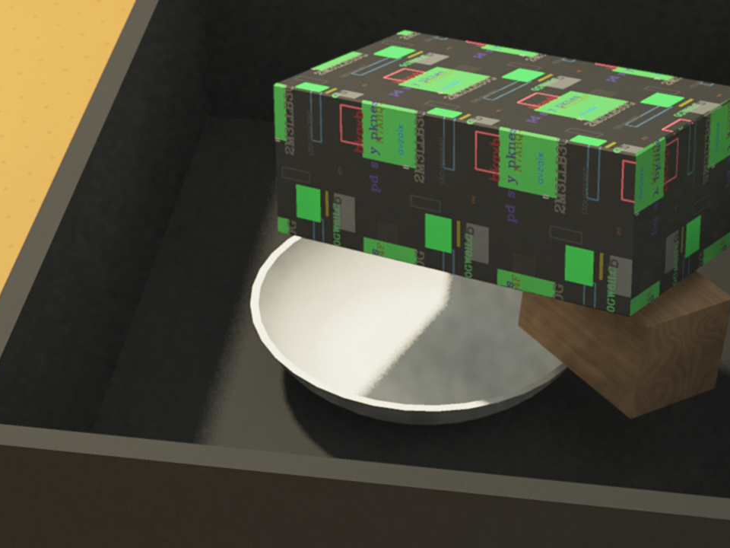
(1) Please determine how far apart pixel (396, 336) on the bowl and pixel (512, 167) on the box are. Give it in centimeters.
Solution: 15.7 centimeters
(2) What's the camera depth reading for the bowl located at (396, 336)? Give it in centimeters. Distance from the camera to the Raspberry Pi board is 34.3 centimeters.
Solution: 91.1 centimeters
